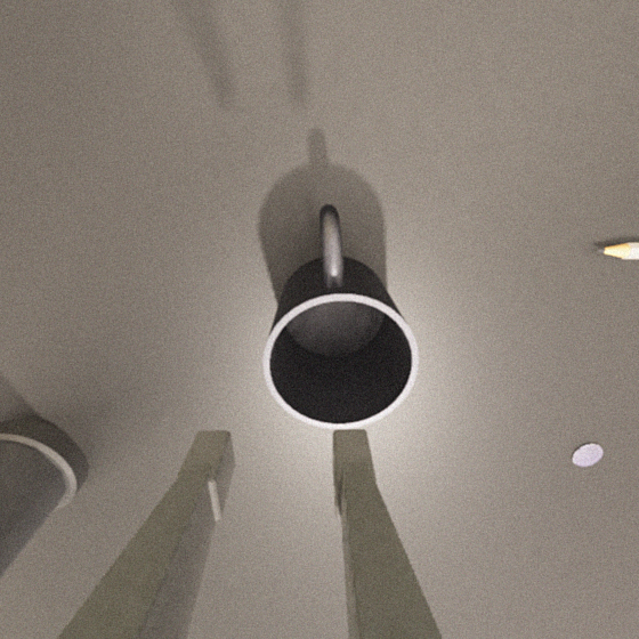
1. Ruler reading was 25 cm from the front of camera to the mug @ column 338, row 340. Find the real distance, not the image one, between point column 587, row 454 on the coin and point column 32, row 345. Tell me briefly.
It comes to 46.5 cm.
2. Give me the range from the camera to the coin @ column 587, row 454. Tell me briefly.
Depth: 29.9 cm.
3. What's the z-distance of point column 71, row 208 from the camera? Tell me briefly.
The camera is 21.6 cm from point column 71, row 208.
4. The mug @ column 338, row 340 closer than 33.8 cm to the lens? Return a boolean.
true
